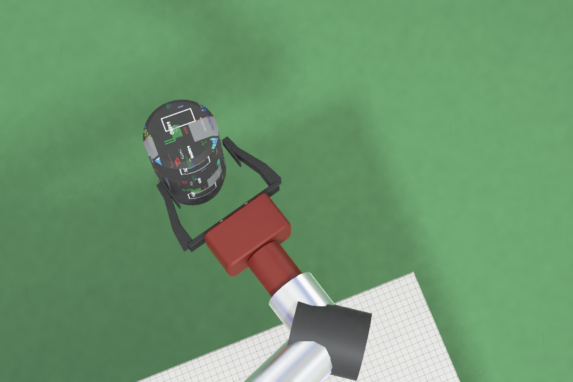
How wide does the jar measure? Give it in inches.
Maybe 3.2 inches.

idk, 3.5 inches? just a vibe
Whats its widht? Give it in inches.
roughly 3.2 inches

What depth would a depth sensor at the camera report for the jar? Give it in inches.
It's about 46.8 inches away.

